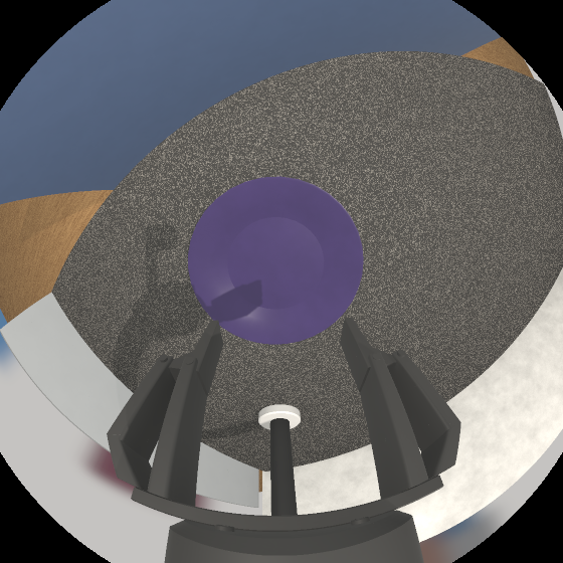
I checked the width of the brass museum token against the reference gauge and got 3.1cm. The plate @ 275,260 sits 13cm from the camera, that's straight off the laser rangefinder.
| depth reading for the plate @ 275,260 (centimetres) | 13 |
